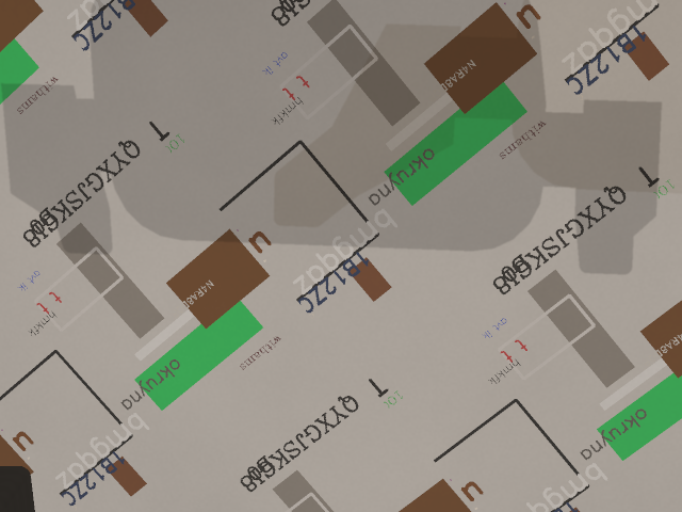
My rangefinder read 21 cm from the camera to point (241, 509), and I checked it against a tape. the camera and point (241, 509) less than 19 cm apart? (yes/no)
no

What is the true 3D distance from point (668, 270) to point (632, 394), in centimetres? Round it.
about 3 cm

